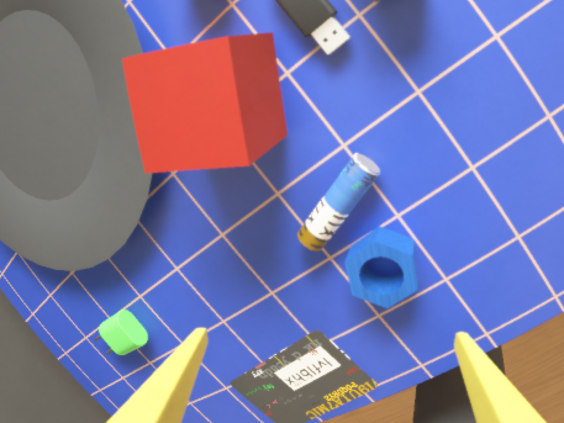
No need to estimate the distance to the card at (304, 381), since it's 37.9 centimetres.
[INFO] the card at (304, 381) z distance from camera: 37.9 centimetres
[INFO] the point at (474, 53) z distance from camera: 24.1 centimetres
